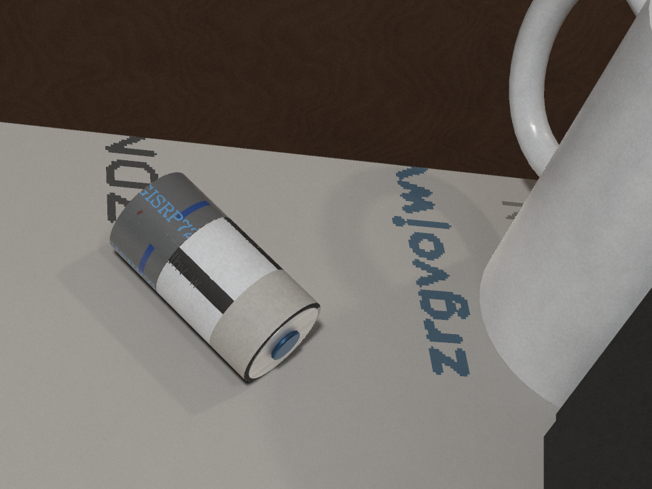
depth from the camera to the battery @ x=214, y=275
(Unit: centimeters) 35.5 cm.
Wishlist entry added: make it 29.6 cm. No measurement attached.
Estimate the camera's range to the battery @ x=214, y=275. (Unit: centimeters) 35.5 cm.
